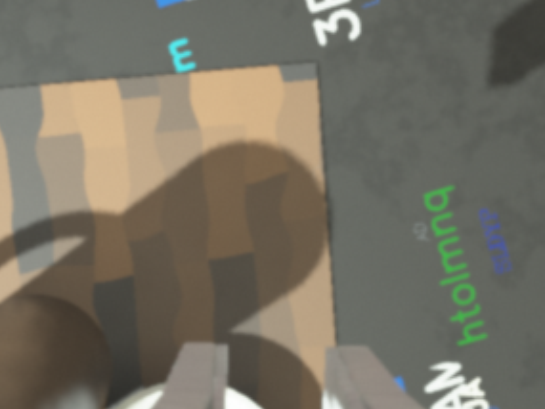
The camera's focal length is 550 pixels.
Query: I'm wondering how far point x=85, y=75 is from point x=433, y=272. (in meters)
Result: 0.177 meters
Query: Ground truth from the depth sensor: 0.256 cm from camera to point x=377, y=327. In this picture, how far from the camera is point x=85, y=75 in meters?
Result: 0.228 meters
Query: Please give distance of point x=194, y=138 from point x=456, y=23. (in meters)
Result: 0.124 meters
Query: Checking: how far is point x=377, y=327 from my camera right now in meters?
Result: 0.256 cm can't be right. It looks like about 0.256 meters.
